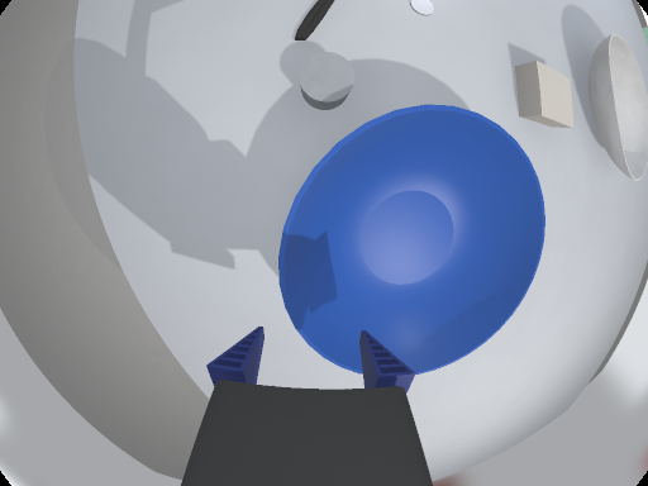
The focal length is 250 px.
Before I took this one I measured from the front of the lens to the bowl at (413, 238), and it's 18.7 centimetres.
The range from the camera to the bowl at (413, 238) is 18.7 centimetres.
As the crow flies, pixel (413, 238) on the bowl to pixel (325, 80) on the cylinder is 13.2 centimetres.
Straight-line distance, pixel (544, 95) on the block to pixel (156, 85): 31.7 centimetres.
